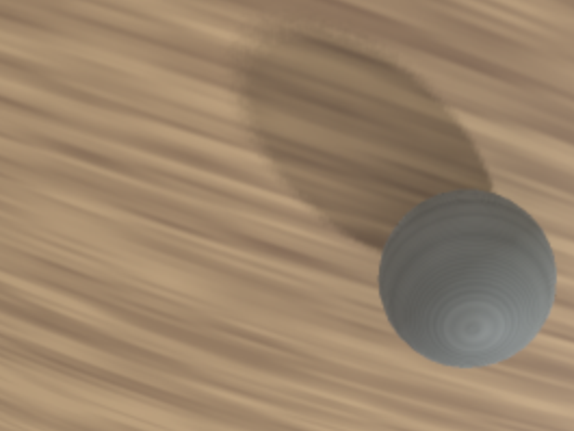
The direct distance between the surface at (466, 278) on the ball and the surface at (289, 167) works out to 59 mm.
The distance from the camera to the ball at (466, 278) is 145 mm.
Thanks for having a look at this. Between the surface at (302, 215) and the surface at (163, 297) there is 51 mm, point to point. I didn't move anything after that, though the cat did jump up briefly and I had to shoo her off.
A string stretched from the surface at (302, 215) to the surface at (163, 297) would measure 51 mm.
